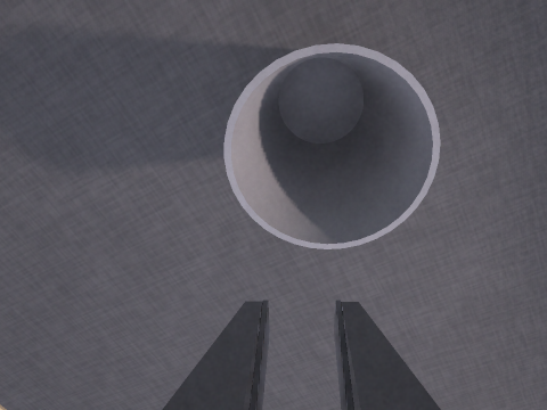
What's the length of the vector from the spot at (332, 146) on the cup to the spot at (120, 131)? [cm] 15 cm
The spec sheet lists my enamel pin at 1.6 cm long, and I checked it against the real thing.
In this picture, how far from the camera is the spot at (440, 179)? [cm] 28.2 cm
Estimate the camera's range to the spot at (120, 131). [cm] 28.4 cm
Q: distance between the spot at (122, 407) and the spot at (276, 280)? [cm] 23.7 cm
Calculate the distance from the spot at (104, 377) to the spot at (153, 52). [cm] 32.2 cm
